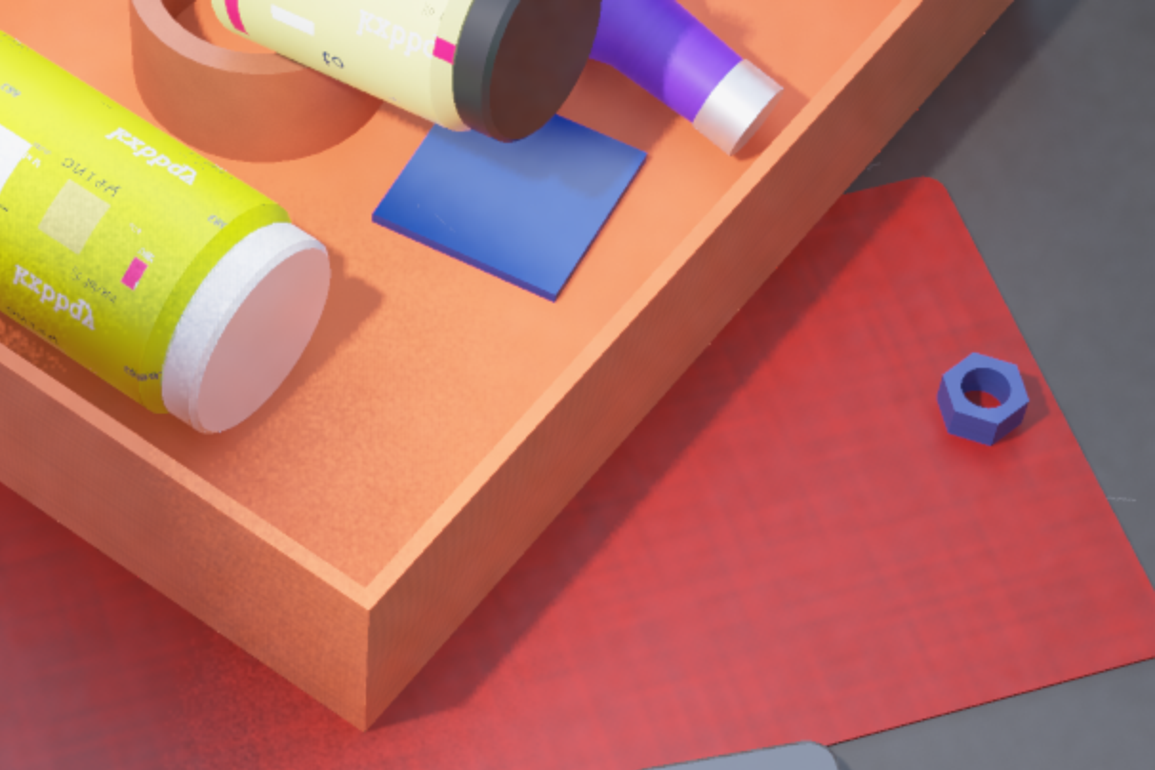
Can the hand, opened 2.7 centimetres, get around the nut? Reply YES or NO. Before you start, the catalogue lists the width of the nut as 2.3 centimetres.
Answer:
YES
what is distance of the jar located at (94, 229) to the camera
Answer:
81.6 centimetres
